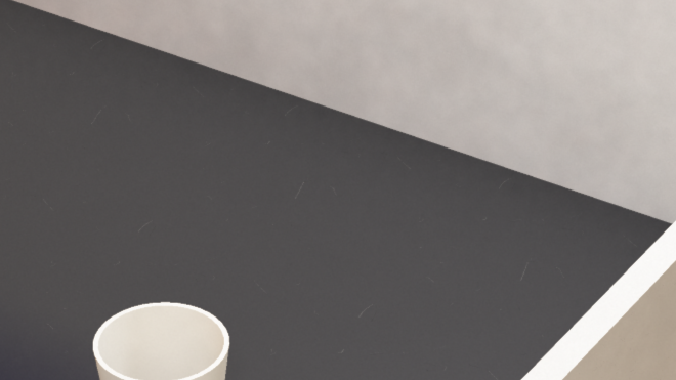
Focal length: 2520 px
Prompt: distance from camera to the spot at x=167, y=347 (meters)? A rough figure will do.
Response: 1.6 m

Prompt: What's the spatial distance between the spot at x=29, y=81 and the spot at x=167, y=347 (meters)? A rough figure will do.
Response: 0.5 m

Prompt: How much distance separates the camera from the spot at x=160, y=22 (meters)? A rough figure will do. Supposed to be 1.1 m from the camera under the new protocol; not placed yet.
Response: 2 m

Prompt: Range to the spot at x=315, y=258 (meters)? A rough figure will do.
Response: 1.8 m

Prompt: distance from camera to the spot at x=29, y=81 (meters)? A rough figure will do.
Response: 2 m

